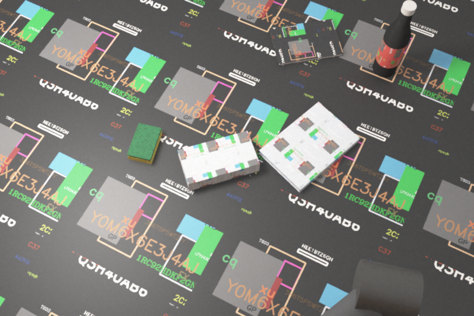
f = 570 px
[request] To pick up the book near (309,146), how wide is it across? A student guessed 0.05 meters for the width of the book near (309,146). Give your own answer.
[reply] 0.14 meters
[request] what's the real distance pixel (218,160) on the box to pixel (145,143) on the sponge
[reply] 0.19 meters
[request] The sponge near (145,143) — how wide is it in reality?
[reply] 0.06 meters
